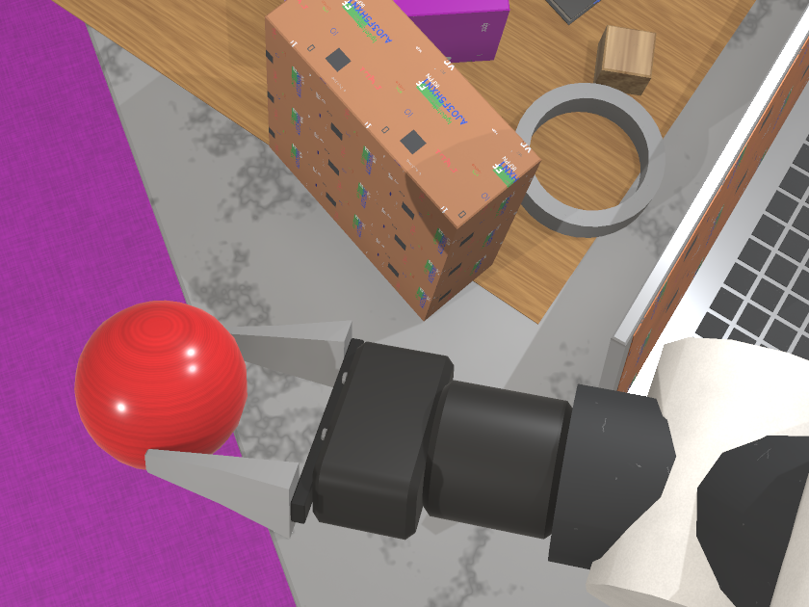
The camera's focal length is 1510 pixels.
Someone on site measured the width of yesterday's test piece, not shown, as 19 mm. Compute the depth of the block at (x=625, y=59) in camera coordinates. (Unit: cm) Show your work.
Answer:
Actual size ≈ 3.6 cm
Edge pixels: (597, 55), (652, 64)
Size in pixels = √((652 - 597)² + (64 - 55)²) = 56 px
Distance = focal length · actual size / size in pixels = 1510 · 3.6 / 56 = 97.1 cm
